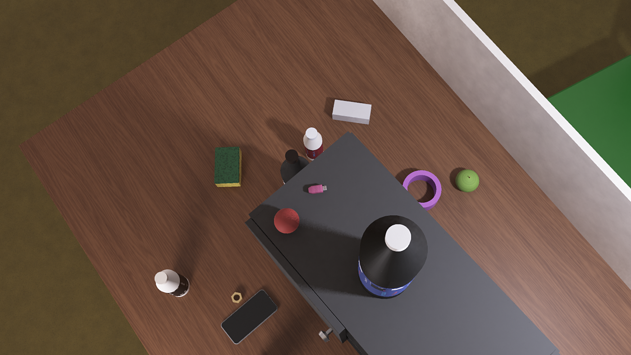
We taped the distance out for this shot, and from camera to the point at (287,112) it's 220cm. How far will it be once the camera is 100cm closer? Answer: 120cm
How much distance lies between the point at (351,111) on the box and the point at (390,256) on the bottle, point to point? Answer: About 123.6cm
